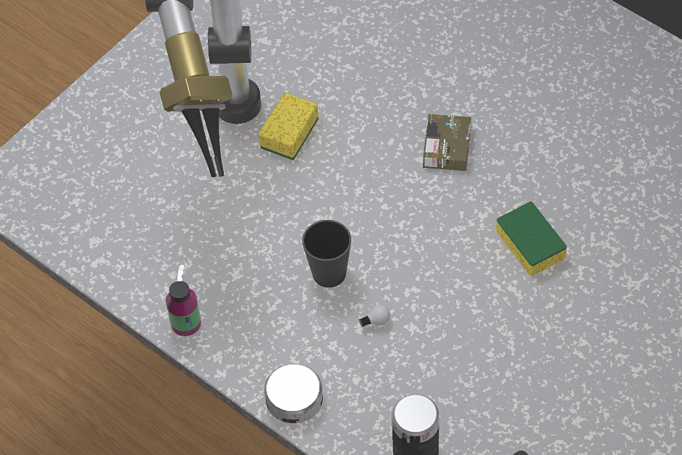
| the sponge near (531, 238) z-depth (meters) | 2.8 |
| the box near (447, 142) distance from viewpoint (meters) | 2.9 |
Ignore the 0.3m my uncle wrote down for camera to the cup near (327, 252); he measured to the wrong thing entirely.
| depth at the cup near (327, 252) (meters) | 2.8 |
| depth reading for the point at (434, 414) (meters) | 2.6 |
